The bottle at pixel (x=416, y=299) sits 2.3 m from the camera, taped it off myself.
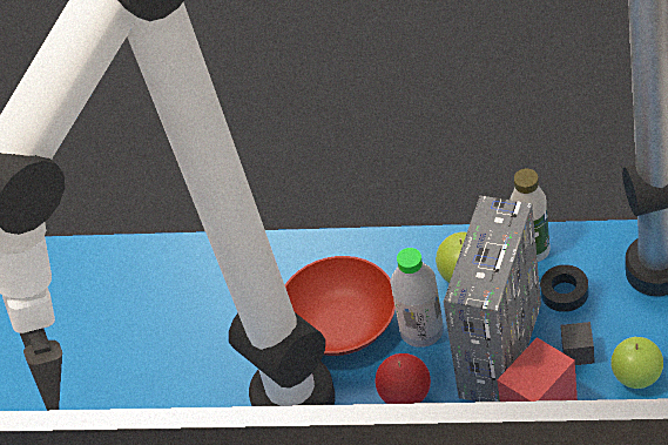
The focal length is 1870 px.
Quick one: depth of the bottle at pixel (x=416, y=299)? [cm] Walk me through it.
Depth = 230.0 cm (given)
So the depth is 230.0 cm.
